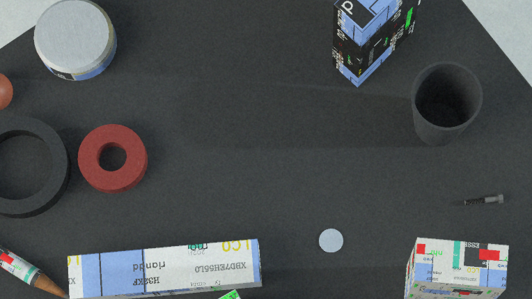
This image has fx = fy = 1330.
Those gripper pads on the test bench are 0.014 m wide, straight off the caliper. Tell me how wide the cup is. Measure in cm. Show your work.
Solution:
Depth ≈ 135.8 cm
Edges: (415, 128), (471, 71)
Span in the image = √((471 - 415)² + (128 - 71)²) = 80 px
True span = depth · span in the image / focal length = 135.8 · 80 / 1330 = 8.2 cm
